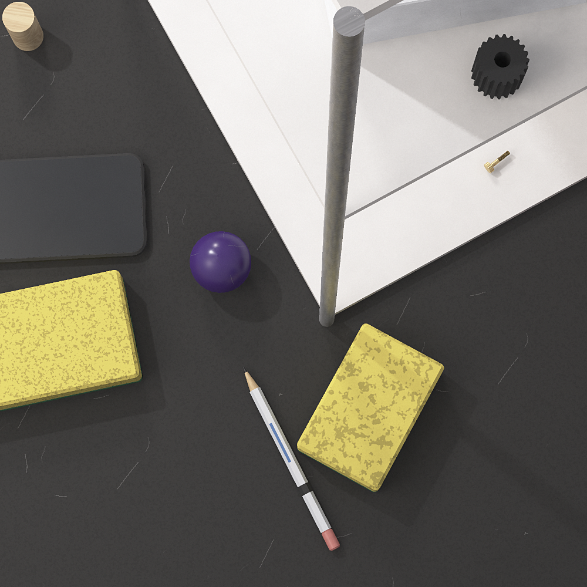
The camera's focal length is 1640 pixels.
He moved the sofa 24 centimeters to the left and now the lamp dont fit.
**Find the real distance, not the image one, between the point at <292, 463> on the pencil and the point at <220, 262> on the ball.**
About 13.7 centimeters

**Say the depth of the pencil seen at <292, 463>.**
About 105.3 centimeters

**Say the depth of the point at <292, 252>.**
About 107.6 centimeters

